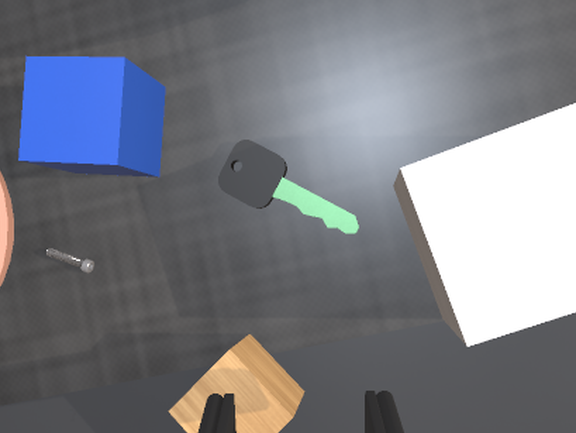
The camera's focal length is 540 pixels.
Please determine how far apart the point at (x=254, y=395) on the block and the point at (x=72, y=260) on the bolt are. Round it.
9cm
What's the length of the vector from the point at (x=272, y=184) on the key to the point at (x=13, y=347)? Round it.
12cm
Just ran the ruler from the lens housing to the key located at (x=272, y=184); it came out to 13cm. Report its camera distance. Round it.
13cm
